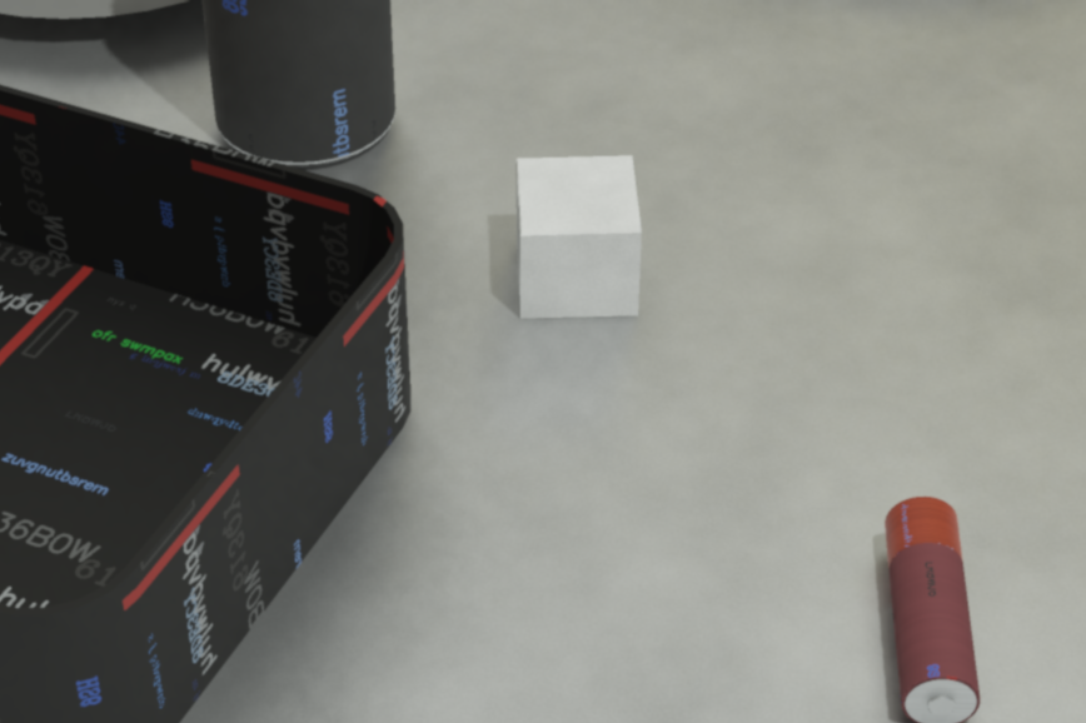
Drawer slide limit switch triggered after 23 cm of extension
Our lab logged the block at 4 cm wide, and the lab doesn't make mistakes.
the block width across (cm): 4
